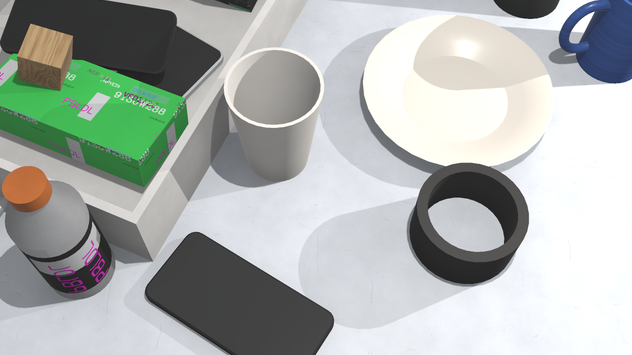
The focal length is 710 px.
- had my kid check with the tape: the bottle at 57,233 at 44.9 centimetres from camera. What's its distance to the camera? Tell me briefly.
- Using the given value, 44.9 centimetres.
